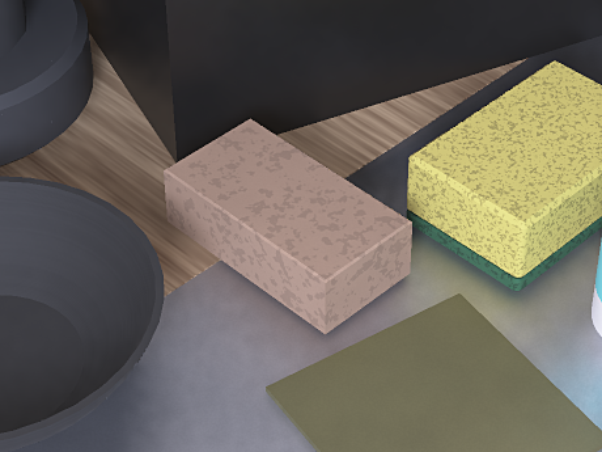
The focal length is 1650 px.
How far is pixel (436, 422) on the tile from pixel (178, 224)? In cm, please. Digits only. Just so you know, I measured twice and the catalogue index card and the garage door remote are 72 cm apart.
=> 13.8
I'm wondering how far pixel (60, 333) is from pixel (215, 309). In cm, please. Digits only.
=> 5.7
